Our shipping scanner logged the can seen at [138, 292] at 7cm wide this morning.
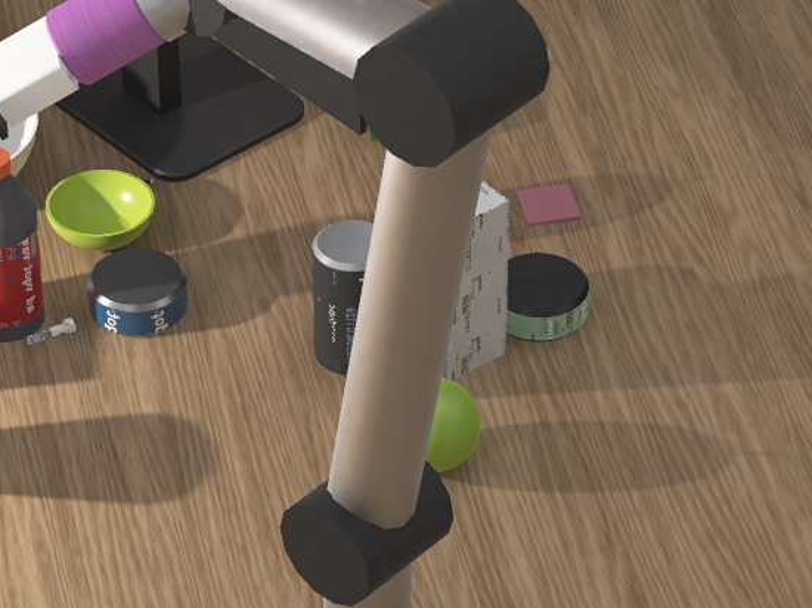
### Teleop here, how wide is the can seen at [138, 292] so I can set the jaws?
7cm

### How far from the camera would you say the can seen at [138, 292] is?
259cm

